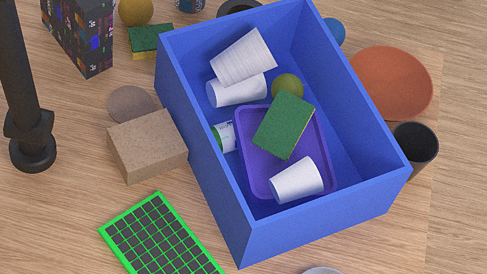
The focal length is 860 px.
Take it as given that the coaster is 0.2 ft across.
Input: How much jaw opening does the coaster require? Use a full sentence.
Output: In reality, the coaster is 0.2 ft wide.
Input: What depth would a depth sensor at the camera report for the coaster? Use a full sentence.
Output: Relative to the camera, the coaster sits at a depth of 3.9 ft.
